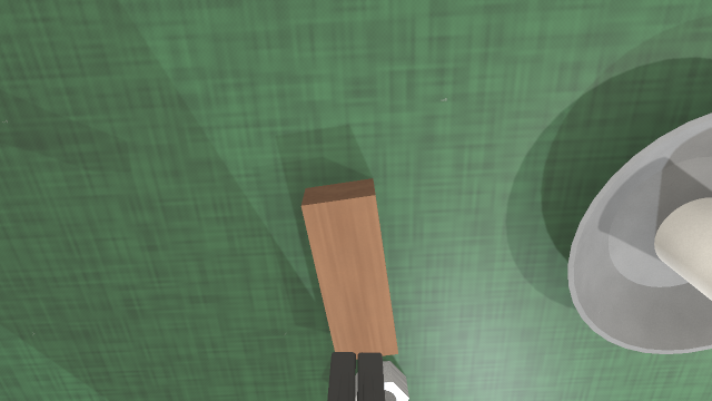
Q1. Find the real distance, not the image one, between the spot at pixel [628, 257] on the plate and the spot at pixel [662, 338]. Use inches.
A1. 2.1 inches

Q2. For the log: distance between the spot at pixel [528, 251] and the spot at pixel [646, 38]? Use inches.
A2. Somewhere around 4.7 inches.

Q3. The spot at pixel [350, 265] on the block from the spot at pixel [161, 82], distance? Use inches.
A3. Around 5 inches, point to point.

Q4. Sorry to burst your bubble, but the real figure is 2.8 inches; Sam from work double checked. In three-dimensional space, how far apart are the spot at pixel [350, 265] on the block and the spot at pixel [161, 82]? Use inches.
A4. From what you told me, 2.8 inches.

